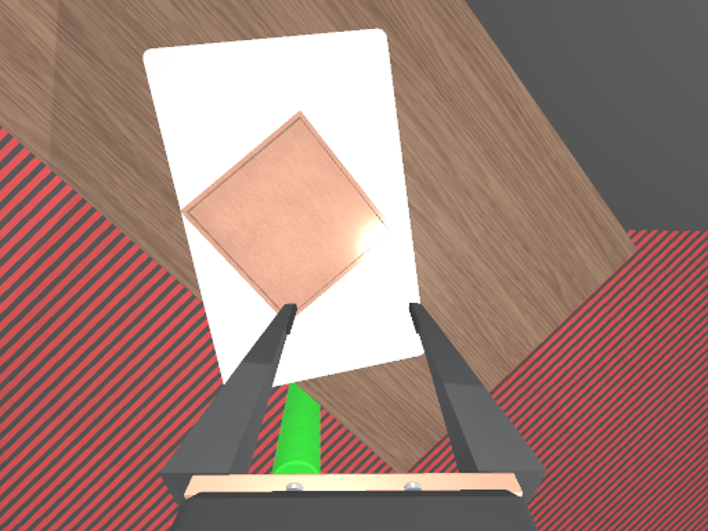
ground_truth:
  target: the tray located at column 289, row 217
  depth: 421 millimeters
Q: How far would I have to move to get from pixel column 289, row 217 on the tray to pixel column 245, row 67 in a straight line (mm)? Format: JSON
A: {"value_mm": 217}
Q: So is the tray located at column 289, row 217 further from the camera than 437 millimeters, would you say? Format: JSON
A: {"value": false}
